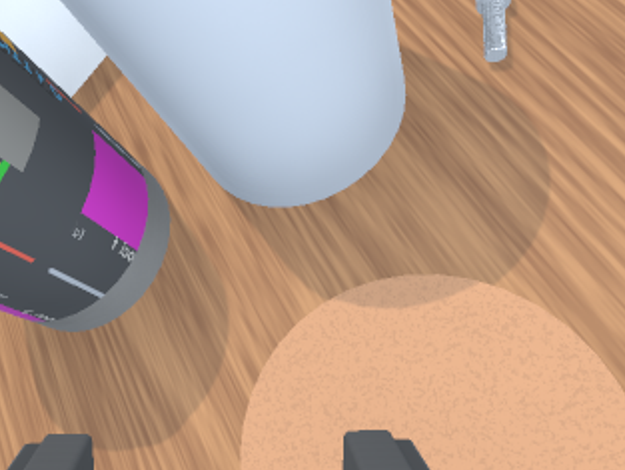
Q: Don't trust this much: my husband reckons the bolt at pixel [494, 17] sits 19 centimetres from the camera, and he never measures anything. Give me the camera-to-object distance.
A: 17.6 centimetres
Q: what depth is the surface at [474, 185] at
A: 16.6 centimetres
